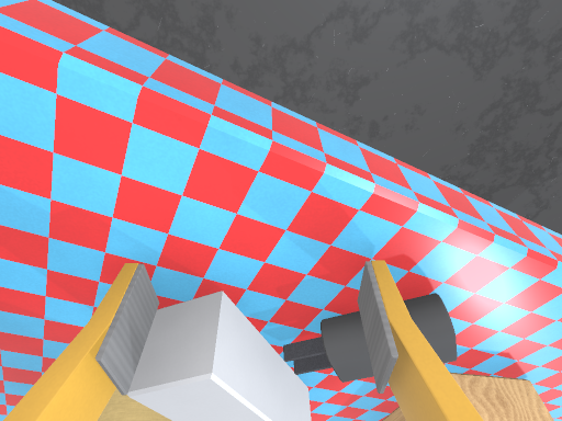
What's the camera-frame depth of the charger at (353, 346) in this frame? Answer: Approx. 11.6 centimetres
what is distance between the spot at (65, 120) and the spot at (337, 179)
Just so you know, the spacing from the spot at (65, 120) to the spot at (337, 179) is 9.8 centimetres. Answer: 9.8 centimetres
